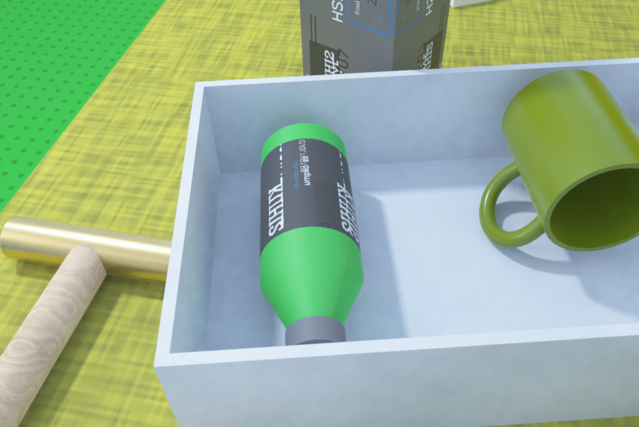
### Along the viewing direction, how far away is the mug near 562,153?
0.318m.

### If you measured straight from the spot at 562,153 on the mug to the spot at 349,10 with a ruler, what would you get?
0.159m.

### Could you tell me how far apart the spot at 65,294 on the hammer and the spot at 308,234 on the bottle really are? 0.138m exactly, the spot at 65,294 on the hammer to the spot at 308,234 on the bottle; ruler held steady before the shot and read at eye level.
0.138m.

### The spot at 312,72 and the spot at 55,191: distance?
0.199m.

